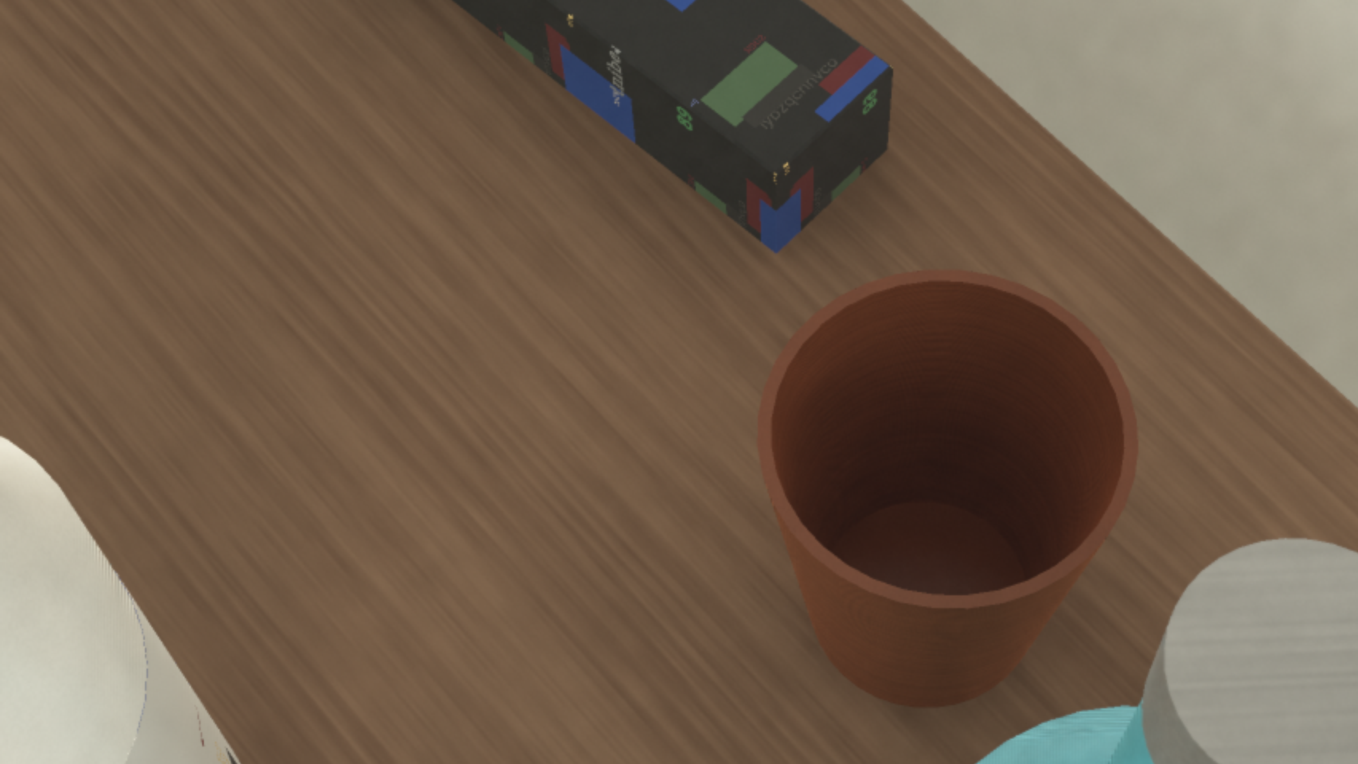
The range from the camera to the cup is 22.5in.
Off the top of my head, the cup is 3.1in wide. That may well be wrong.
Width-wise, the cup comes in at 3.2in.
